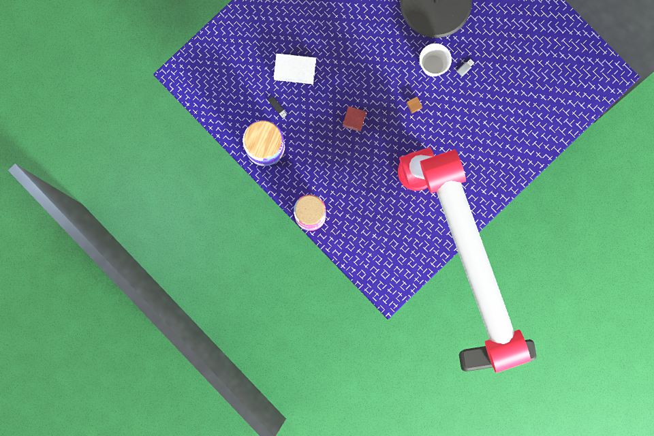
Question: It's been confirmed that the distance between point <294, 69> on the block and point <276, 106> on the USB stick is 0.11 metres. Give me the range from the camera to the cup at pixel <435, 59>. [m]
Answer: ~4.51 metres

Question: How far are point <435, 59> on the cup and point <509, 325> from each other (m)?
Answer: ~0.95 metres

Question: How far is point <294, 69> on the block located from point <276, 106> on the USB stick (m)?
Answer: 0.11 metres

